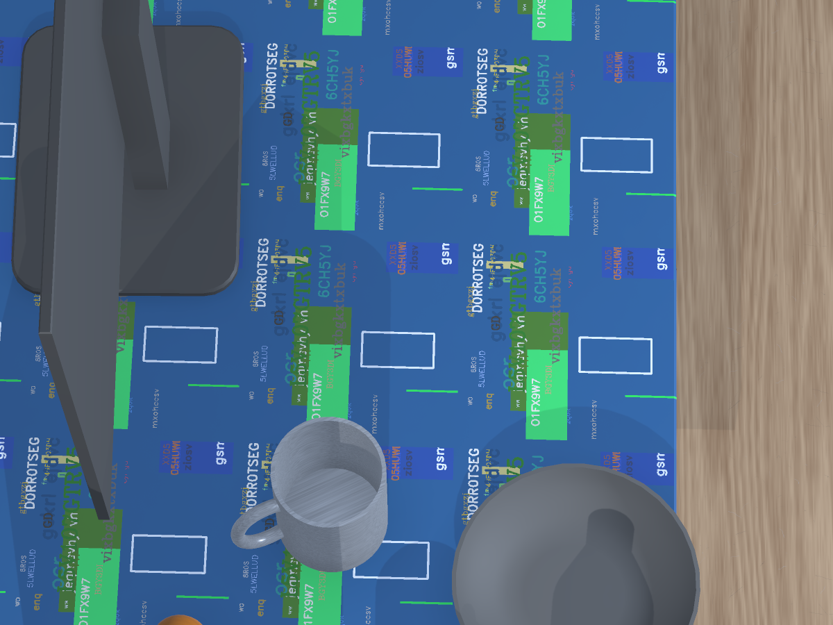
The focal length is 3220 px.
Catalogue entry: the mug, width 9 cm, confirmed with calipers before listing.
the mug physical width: 9 cm
